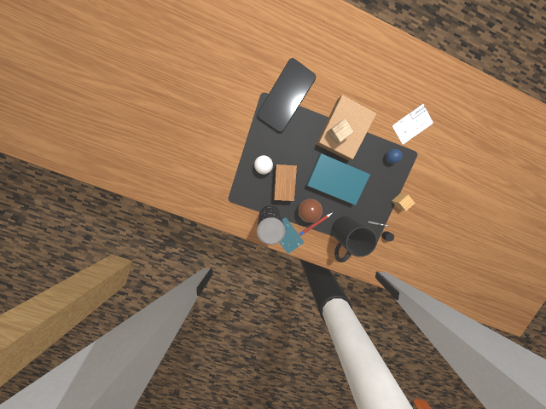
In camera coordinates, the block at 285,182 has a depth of 17.2 inches.
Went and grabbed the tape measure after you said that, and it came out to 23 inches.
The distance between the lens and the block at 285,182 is 23 inches.
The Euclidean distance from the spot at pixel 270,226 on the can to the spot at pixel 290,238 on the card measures 8.5 inches.
